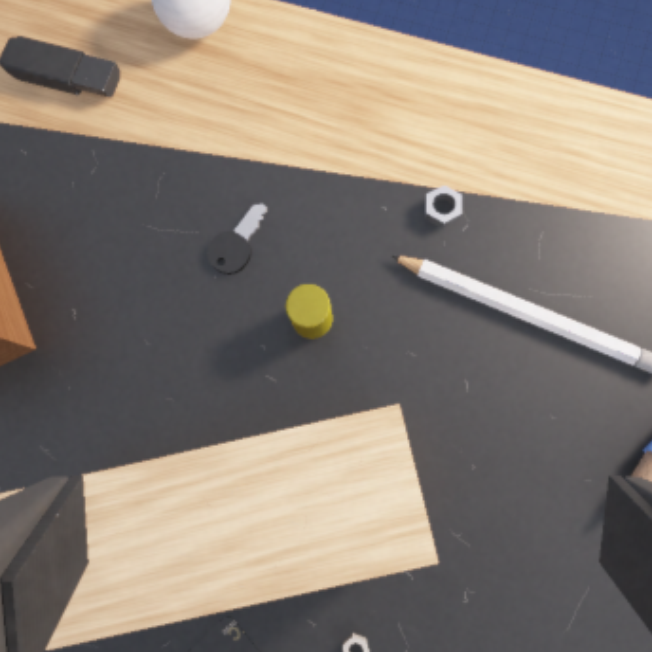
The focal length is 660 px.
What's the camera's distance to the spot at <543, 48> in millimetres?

1237 mm

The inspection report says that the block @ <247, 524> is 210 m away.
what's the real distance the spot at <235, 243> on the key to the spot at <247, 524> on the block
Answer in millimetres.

141 mm

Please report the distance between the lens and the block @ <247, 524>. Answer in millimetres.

I think there's been a mix-up: it looks like 212 mm, not 210 m.

